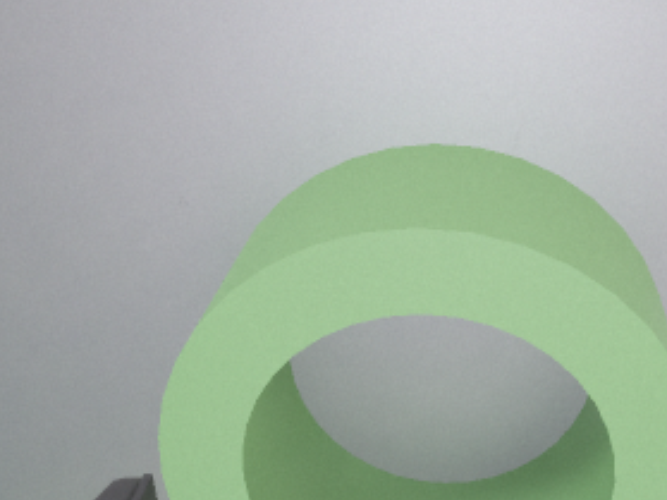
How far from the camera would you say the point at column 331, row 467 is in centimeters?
23.8 centimeters.

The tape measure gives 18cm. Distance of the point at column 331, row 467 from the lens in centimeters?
18 centimeters.

